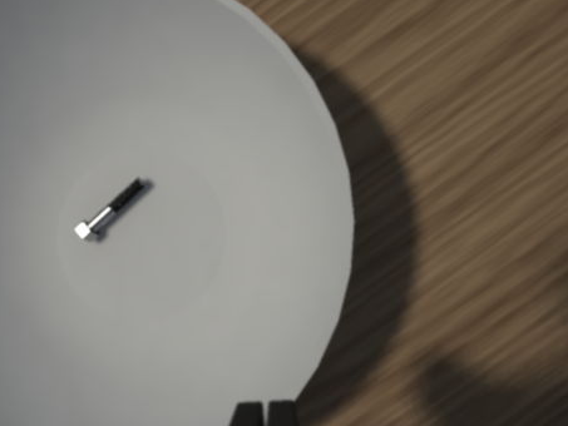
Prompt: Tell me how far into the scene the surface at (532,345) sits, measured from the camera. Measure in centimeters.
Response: 17 cm, roughly.

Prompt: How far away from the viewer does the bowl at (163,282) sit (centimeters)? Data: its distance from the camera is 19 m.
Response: 19 m can't be right. It looks like about 19 cm.

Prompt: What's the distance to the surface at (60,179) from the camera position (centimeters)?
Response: Around 20 cm.

